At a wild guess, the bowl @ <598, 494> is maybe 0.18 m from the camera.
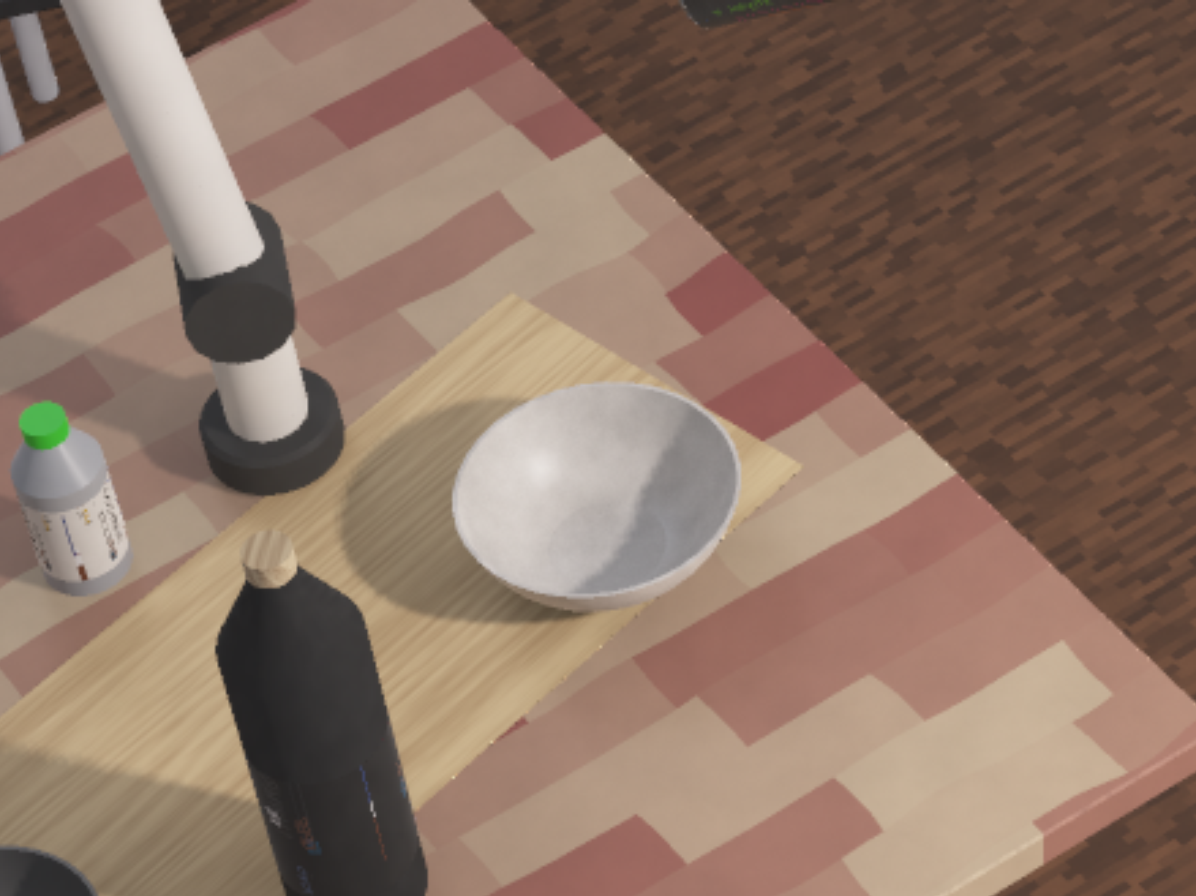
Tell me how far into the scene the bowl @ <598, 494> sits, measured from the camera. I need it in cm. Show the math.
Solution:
True size ≈ 18.2 cm
Edges: (453, 497), (736, 497)
Apparent size = 736 − 453 = 283 px
Focal length ≈ 4410 px
Depth = focal length × true size / apparent size = 4410 × 18.2 / 283 = 283.6 cm
